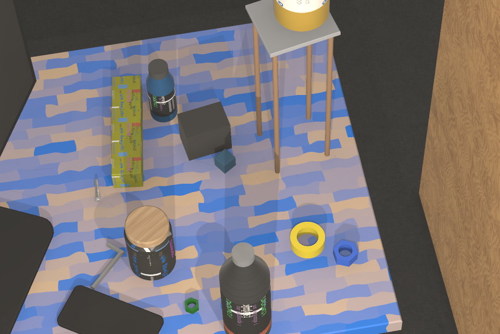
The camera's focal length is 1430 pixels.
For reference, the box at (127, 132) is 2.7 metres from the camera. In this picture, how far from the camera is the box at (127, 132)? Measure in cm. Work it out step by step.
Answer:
Depth = 270.0 cm (as stated)
Answer: 270.0 cm
